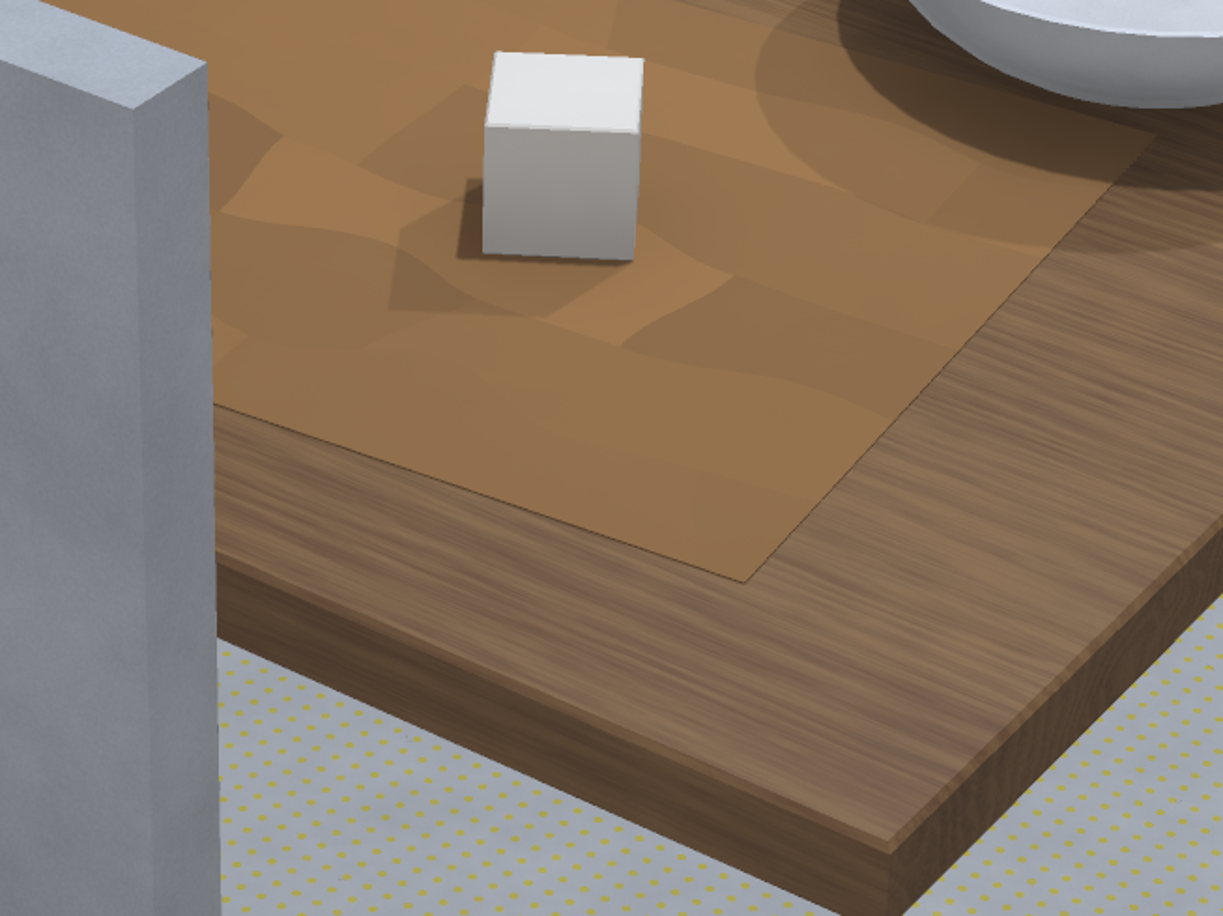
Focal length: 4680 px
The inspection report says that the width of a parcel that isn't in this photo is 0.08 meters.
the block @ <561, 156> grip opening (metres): 0.05
